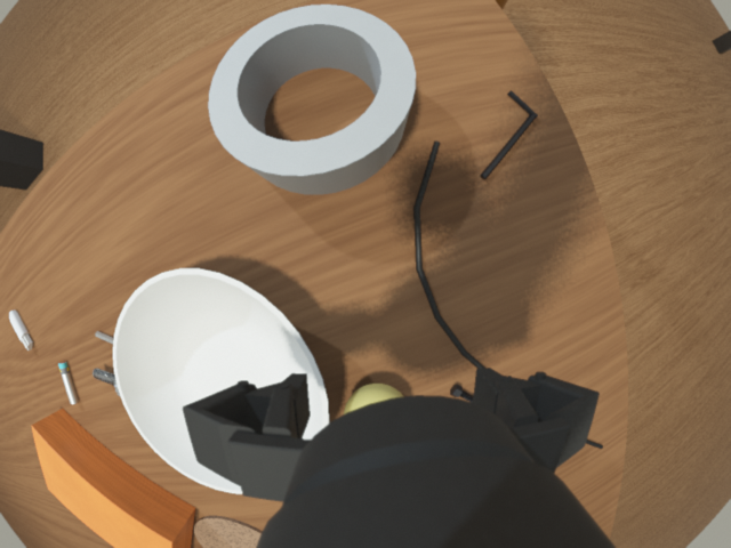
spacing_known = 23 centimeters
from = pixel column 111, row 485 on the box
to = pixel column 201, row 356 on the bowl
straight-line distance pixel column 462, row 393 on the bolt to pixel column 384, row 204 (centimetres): 16.2
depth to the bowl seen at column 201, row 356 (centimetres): 23.1
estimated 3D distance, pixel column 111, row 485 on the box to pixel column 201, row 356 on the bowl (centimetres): 23
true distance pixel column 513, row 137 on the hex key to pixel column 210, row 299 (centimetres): 27.4
